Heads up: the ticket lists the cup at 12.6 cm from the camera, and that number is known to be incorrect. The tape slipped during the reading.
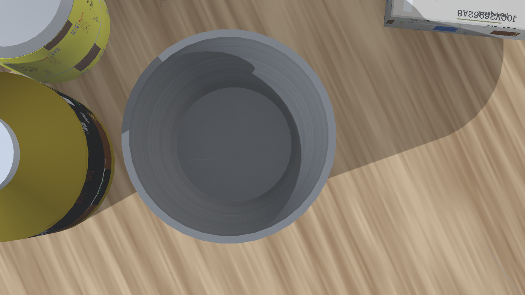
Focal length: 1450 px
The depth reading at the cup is 66.7 cm.
